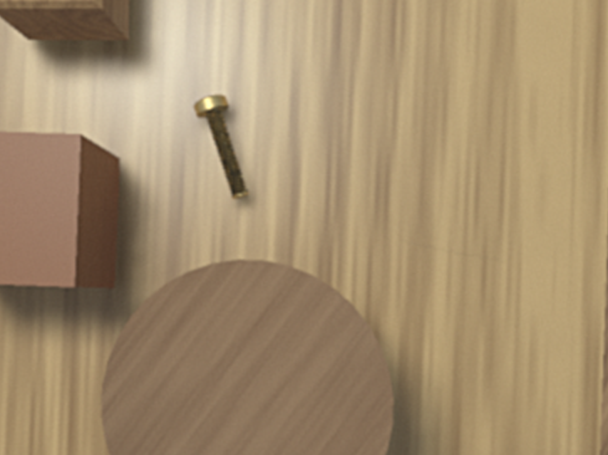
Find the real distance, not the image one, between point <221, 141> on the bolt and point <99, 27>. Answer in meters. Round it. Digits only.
0.04
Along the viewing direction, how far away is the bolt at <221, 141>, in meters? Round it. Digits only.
0.24
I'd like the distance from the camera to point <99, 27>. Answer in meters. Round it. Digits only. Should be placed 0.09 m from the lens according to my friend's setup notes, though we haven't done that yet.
0.24
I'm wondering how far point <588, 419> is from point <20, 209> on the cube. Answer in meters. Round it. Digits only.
0.16
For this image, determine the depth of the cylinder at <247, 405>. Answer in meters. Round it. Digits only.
0.18
